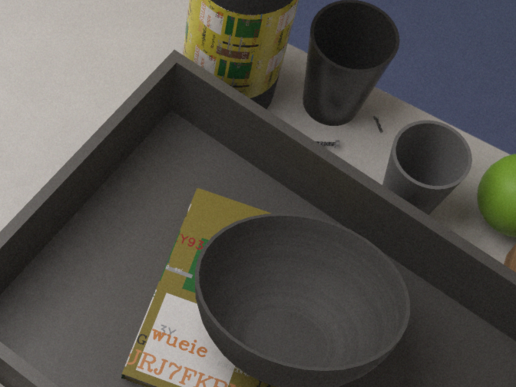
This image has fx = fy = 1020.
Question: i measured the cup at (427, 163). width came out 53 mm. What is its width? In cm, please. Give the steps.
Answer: Real size ≈ 5.3 cm, as given
There's nothing to calculate: the width is 5.3 cm.
